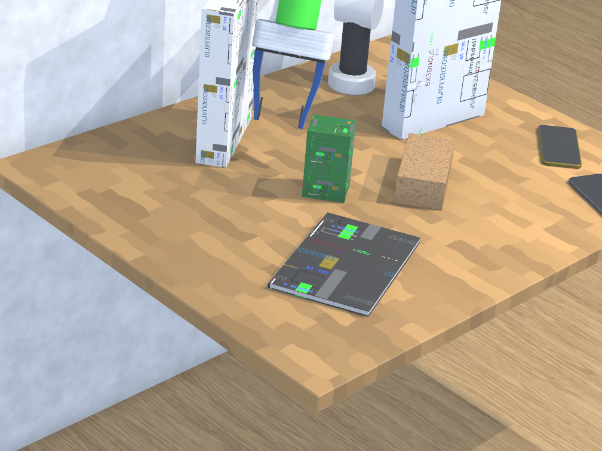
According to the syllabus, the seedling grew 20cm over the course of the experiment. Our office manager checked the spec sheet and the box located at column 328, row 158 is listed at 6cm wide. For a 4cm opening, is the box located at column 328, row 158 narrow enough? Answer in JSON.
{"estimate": false}
